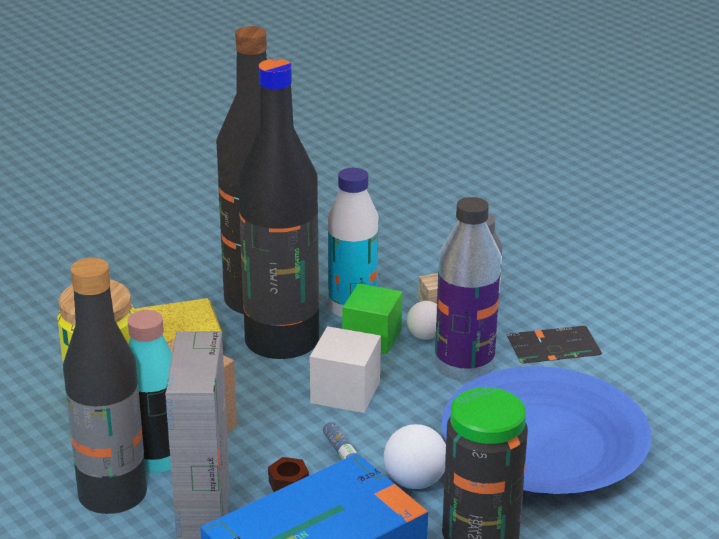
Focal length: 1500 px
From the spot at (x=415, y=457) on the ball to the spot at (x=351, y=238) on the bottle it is 11.8 inches.
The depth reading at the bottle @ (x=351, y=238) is 59.6 inches.
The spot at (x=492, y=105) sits 79.3 inches from the camera.
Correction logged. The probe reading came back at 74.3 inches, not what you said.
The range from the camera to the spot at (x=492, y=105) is 74.3 inches.
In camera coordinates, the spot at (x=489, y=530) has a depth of 45.3 inches.
